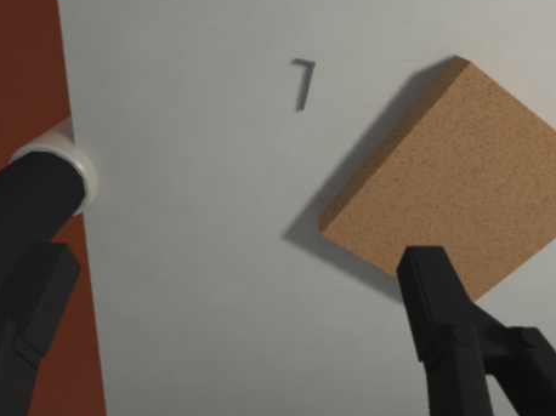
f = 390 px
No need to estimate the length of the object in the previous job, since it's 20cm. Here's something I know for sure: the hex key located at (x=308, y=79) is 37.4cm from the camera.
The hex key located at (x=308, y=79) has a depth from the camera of 37.4cm.
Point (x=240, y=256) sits 48.5cm from the camera.
